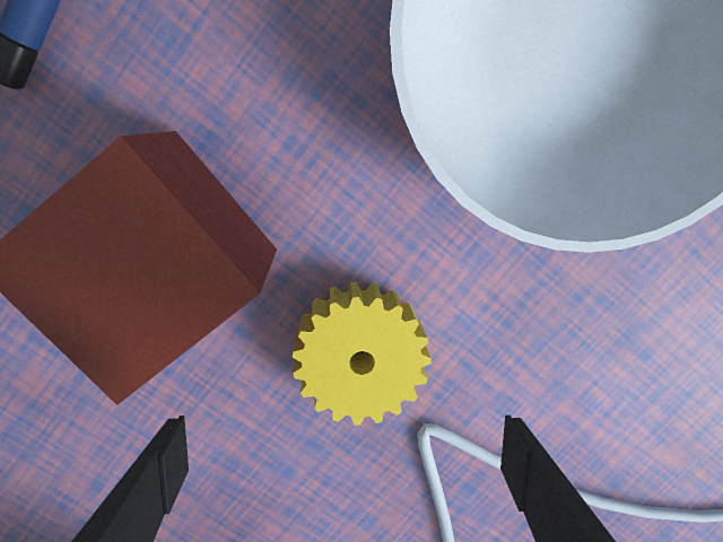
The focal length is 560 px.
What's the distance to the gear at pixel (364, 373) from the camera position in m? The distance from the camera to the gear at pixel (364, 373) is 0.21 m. 0.21 m
